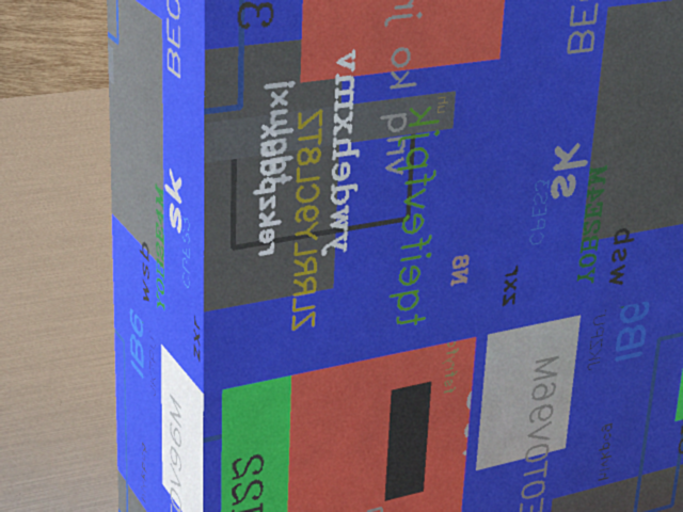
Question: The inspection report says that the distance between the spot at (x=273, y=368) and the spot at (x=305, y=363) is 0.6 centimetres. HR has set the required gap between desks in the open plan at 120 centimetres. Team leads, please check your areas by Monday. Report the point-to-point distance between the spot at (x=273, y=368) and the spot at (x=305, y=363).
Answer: 0.6 centimetres.

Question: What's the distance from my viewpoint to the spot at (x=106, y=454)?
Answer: 50.1 centimetres.

